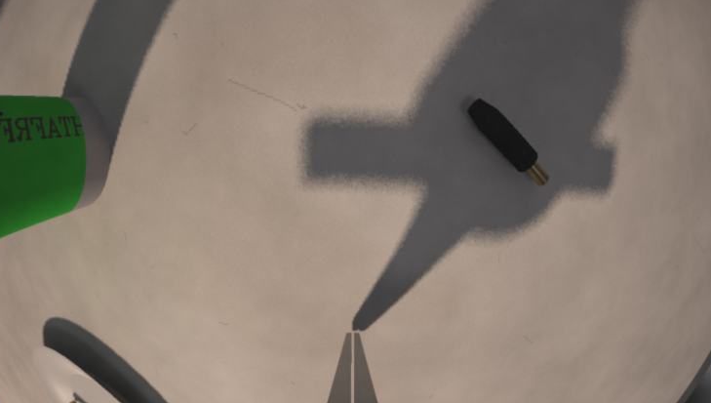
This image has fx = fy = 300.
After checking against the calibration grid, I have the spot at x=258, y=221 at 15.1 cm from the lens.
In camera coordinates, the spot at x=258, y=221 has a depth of 15.1 cm.
